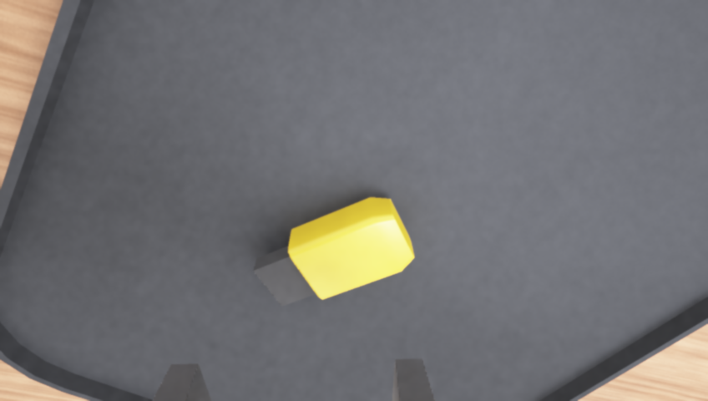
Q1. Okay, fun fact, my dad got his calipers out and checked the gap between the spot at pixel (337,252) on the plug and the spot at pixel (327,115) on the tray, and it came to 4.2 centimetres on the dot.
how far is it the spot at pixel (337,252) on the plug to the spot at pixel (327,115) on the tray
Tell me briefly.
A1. Using the given value, 4.2 centimetres.

